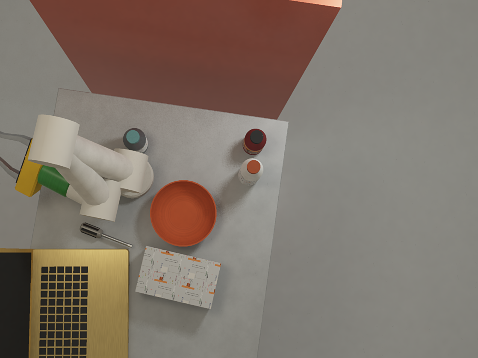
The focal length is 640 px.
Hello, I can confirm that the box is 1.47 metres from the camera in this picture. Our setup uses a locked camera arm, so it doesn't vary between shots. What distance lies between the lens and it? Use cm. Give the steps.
Depth = 147.0 cm (your figure)
No estimate is needed, so the answer is 147.0 cm.
